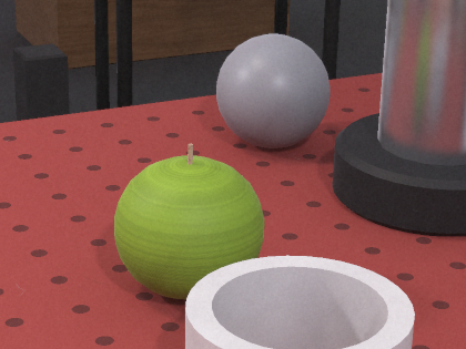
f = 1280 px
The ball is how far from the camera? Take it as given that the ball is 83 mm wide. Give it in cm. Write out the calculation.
Physical span = 8.3 cm, as given
Edge pixels: (222, 116), (323, 65)
Span in pixels = sqrt((323 - 222)**2 + (116 - 65)**2) = 113 px
Depth = focal length * physical span / span in pixels = 1280 * 8.3 / 113 = 94.0 cm
